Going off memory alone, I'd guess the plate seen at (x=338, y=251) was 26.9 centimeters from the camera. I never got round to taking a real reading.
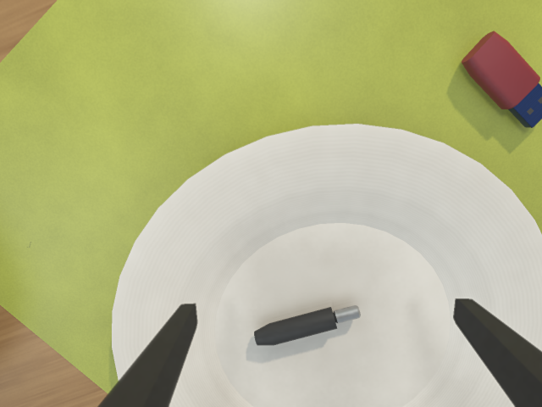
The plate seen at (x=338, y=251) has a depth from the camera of 15 centimeters.
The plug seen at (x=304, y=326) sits 14.9 centimeters from the camera.
